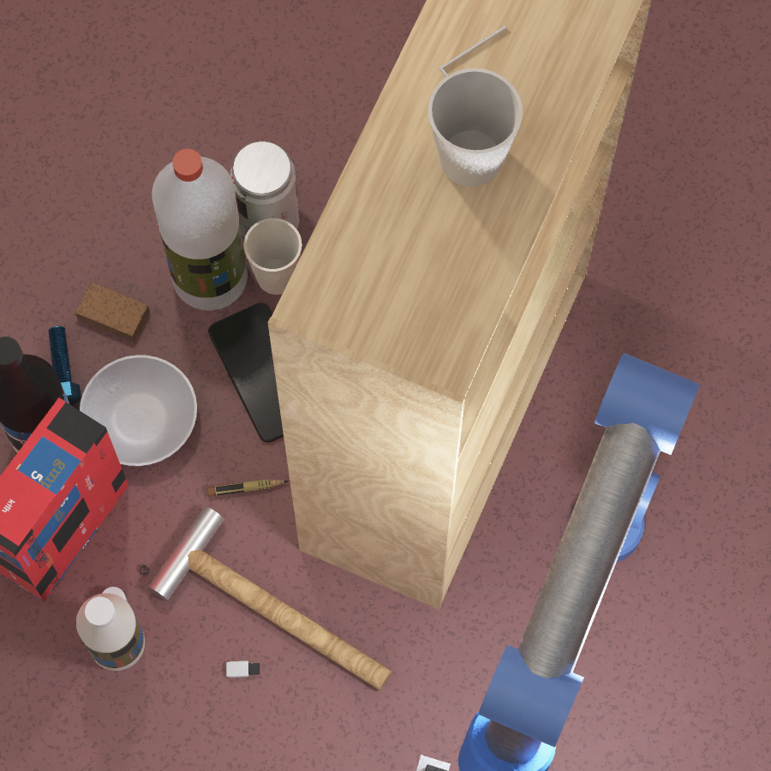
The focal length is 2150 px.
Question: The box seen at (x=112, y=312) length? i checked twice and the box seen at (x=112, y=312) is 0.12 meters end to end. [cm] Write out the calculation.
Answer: Real span = 12.0 cm (given)
There's nothing to calculate: the length is 12.0 cm.
